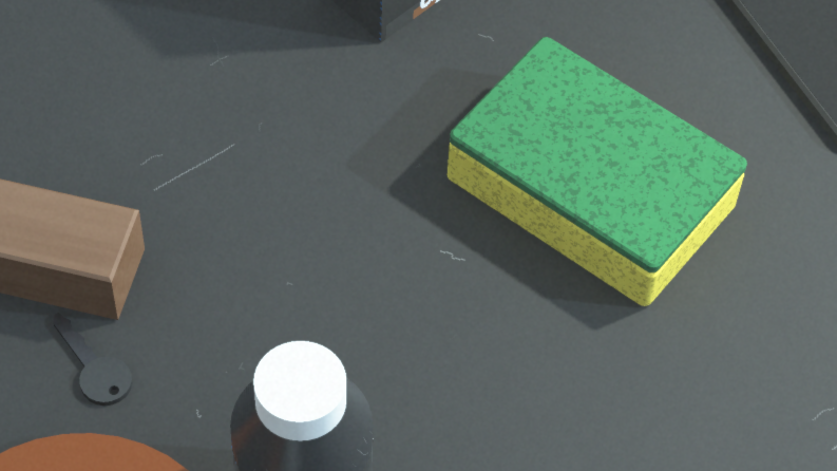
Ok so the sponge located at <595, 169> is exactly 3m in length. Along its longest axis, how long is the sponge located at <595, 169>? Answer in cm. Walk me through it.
3m can't be right, so I'll go by the picture.
Distance ≈ 82.4 cm
Endpoints: (486, 95), (705, 240)
Span in the image = √((705 - 486)² + (240 - 95)²) = 263 px
Focal length ≈ 2120 px
True span = distance · span in the image / focal length = 82.4 · 263 / 2120 = 10.2 cm
